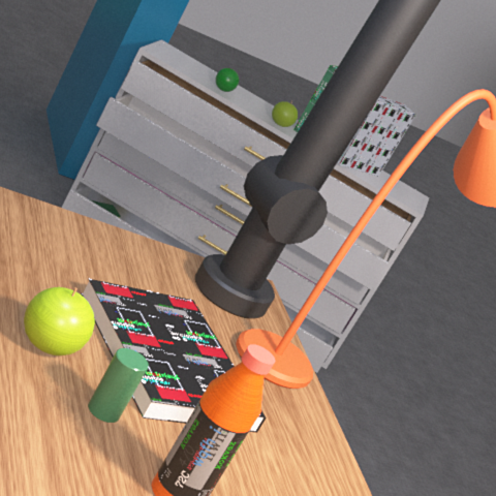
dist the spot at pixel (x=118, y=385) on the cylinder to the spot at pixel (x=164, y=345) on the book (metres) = 0.18
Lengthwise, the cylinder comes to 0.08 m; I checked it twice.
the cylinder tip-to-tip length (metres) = 0.08
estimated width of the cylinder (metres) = 0.04
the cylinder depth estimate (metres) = 1.16
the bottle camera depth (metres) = 1.07
